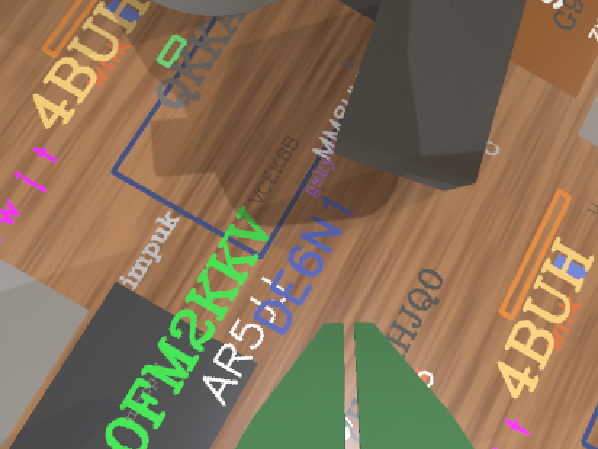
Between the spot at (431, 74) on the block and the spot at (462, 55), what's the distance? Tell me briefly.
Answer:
Roughly 1.2cm in a straight line.
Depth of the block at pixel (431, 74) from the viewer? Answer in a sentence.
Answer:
The block at pixel (431, 74) sits about 10.9cm away.
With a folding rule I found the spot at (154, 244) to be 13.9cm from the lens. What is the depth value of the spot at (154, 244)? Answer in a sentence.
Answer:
The depth is 13.9cm.
